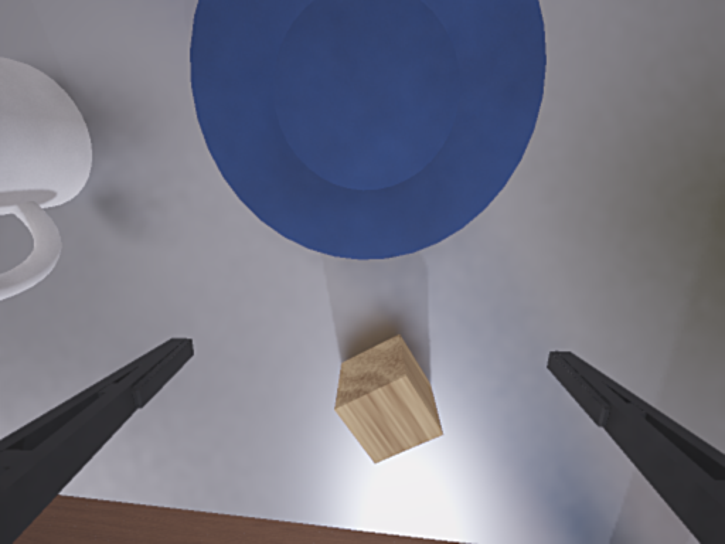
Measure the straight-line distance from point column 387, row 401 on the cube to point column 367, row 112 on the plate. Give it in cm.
14.6

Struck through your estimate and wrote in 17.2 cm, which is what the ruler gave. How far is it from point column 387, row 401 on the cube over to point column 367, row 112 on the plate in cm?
17.2

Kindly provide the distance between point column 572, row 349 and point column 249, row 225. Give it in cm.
24.4

